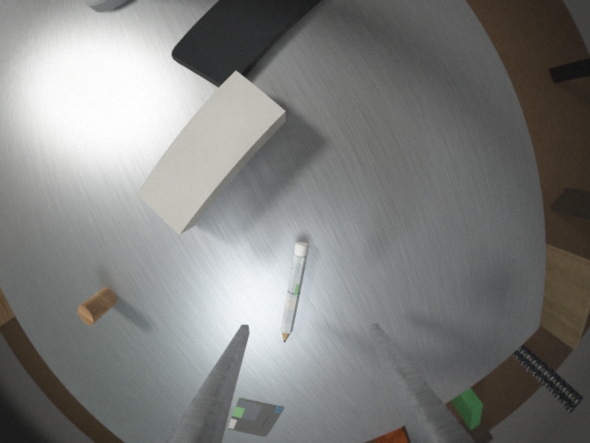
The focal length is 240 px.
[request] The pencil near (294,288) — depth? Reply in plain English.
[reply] It's roughly 7.1in from the lens.
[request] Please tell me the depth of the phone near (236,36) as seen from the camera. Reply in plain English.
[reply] 5.6in from the camera.
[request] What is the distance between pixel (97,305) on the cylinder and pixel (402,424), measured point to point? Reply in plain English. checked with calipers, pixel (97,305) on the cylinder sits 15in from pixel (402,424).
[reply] Based on your figure, 15in.
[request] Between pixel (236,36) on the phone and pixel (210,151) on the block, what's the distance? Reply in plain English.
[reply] It comes to 3.5in.
